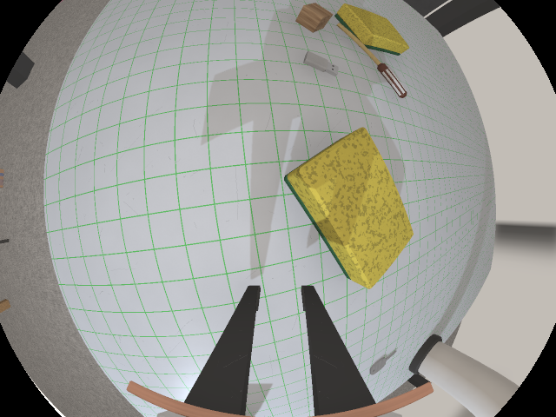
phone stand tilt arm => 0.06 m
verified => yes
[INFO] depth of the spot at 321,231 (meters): 0.13
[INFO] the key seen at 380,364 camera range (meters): 0.16
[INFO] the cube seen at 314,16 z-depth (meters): 0.12
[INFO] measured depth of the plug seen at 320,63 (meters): 0.13
